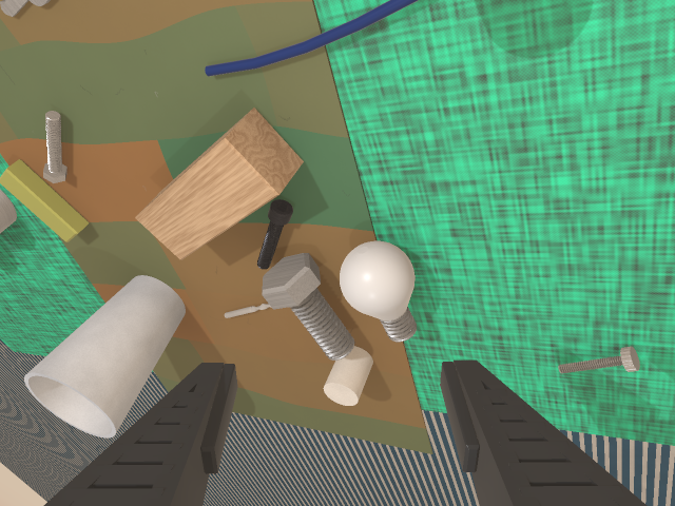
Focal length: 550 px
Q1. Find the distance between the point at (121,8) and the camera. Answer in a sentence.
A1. Measured from the camera, the point at (121,8) is 9.8 in away.

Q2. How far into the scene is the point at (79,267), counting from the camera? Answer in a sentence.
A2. Measured from the camera, the point at (79,267) is 16.6 in away.

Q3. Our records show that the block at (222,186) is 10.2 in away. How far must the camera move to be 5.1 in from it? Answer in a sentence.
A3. It works out to 5.1 in.

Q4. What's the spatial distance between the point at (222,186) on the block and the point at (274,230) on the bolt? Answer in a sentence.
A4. As the crow flies, the point at (222,186) on the block to the point at (274,230) on the bolt is 1.9 in.

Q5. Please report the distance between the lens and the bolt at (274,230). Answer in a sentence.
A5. The bolt at (274,230) is at a depth of 11.7 in.

